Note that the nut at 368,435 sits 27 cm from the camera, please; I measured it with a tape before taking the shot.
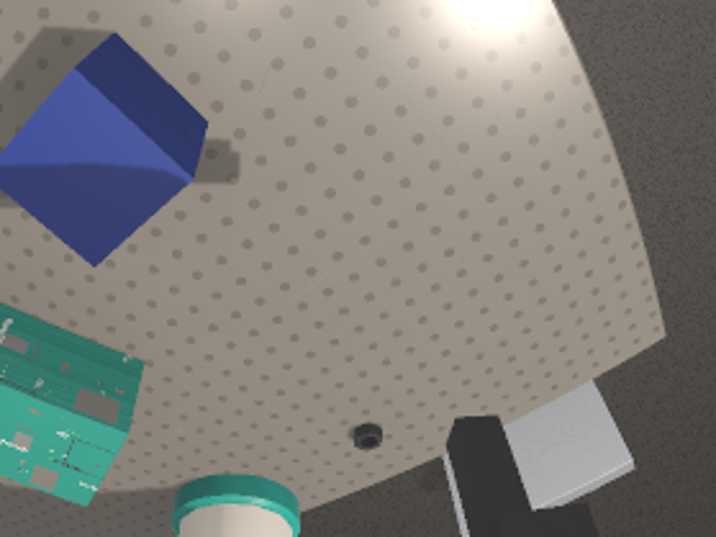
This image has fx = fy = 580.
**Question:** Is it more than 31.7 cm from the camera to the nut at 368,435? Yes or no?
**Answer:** No

